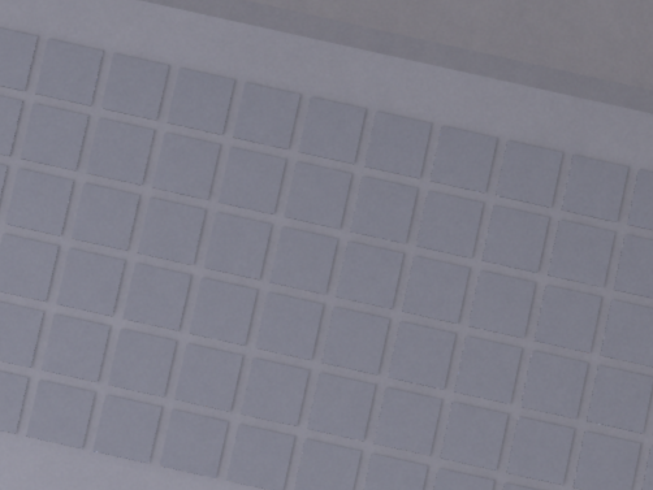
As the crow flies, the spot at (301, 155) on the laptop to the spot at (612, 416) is 4.5 in.
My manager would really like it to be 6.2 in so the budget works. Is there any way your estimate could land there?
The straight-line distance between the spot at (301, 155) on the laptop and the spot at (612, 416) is 4.5 in.
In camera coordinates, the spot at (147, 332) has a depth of 44 in.
